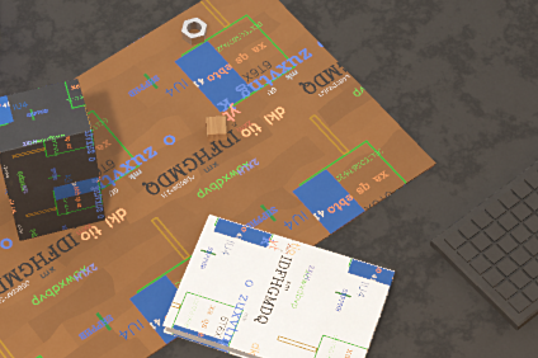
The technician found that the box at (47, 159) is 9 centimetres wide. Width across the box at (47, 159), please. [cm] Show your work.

Actual size ≈ 9.0 cm (from the question)
There's nothing to calculate: the width is 9.0 cm.
